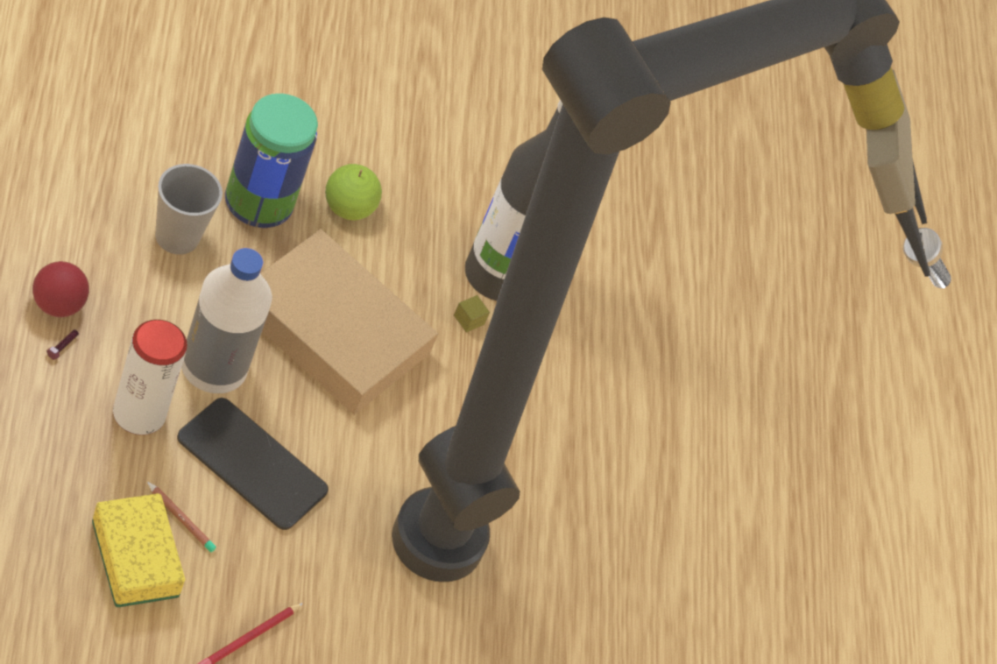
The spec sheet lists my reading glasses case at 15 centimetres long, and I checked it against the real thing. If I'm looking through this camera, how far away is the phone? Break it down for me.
True size ~ 15.0 cm
Endpoints: (196, 415), (308, 511)
Size in pixels = sqrt((308 - 196)**2 + (511 - 415)**2) = 148 px
Focal length ~ 2650 px
Depth = focal length * true size / size in pixels = 2650 * 15.0 / 148 = 268.6 cm
